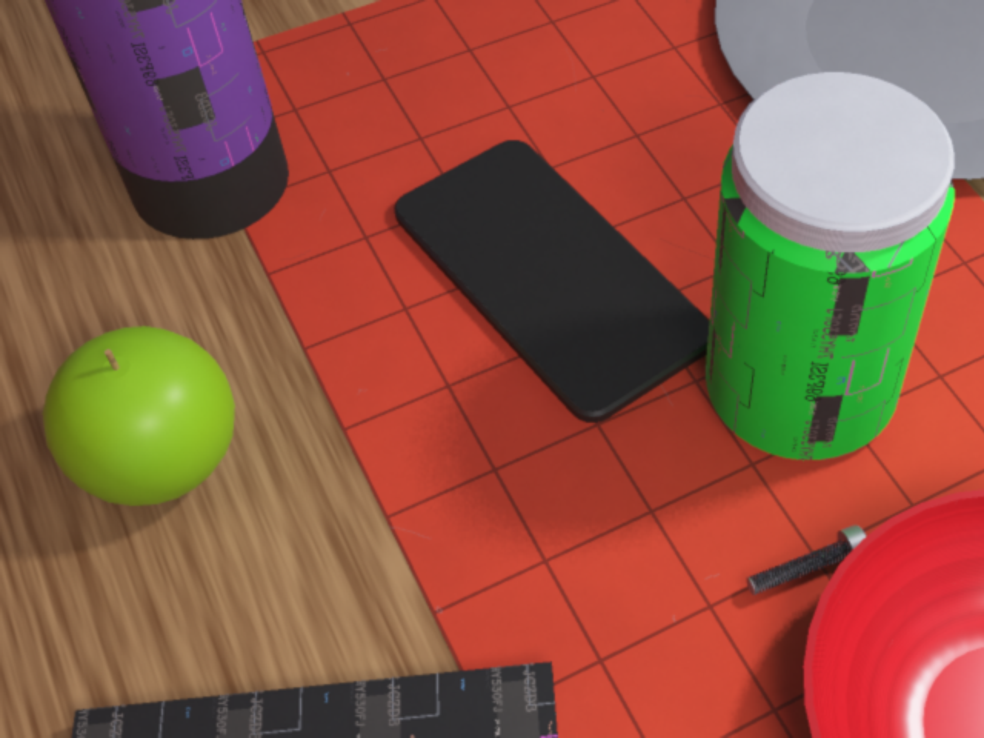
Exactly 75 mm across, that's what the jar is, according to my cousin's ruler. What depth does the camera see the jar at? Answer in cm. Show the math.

True size: about 7.5 cm (from the question)
Edge pixels: (717, 236), (926, 294)
Apparent size = sqrt((926 - 717)^2 + (294 - 236)^2) = 217 px
Focal length: about 1370 px
Distance from the camera = focal length * true size / apparent size = 1370 * 7.5 / 217 = 47.4 cm
